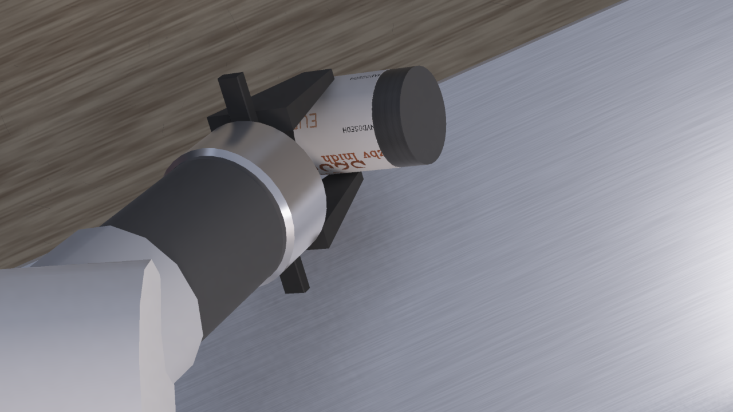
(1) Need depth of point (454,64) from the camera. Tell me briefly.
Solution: Somewhere near 178.5 centimetres.
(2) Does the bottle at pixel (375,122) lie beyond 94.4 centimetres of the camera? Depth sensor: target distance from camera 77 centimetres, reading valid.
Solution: No.
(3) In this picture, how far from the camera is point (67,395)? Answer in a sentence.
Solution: That's 55.2 centimetres.
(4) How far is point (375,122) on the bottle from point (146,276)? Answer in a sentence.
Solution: I get 21.2 centimetres.
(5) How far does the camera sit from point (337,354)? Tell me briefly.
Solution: Depth: 102.4 centimetres.
